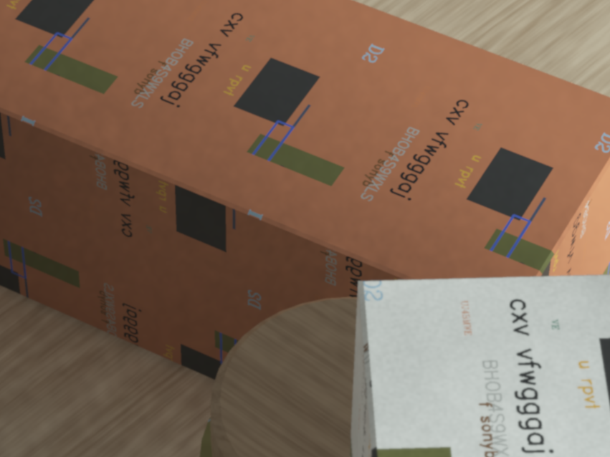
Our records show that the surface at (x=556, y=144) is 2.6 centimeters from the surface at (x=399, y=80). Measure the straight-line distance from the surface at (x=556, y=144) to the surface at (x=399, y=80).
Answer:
2.6 centimeters
